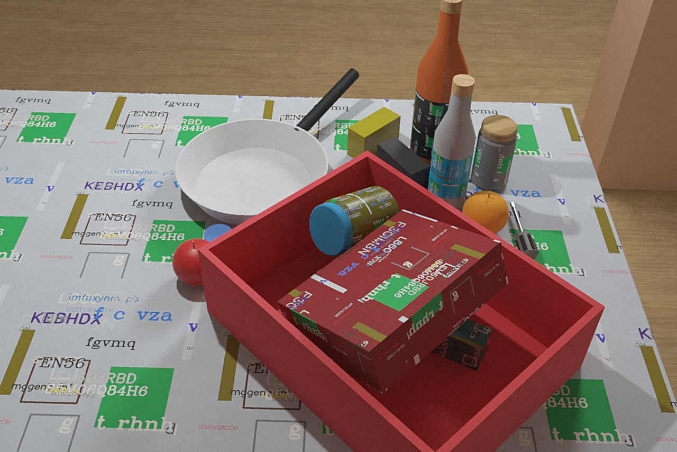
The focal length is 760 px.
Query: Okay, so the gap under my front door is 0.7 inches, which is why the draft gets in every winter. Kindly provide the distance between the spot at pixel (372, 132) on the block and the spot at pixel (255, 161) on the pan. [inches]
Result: 7.9 inches.
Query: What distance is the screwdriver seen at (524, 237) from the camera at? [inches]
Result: 43.9 inches.
